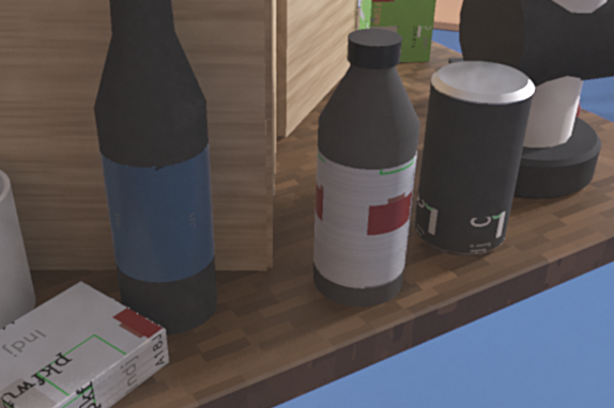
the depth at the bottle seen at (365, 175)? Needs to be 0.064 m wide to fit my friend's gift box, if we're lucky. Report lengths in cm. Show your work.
True size ≈ 5.7 cm
Endpoints: (317, 165), (414, 169)
Apparent size = √((414 - 317)² + (169 - 165)²) = 97 px
Focal length ≈ 750 px
Depth = focal length · true size / apparent size = 750 · 5.7 / 97 = 44.1 cm
